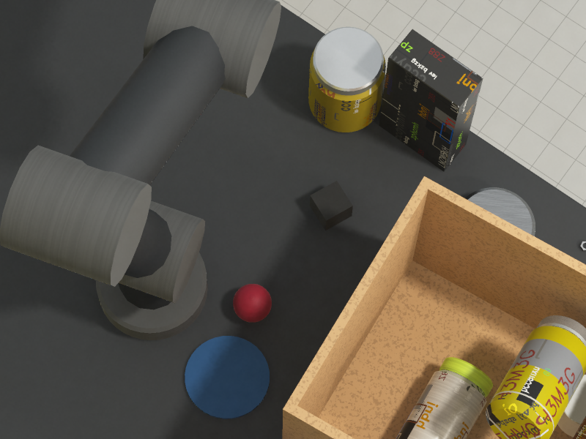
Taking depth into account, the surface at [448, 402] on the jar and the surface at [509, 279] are 0.14 metres apart.
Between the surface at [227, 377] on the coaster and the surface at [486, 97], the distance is 1.2 metres.
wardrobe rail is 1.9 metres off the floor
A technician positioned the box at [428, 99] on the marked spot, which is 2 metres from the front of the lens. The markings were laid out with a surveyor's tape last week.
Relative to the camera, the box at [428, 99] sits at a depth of 2 metres.
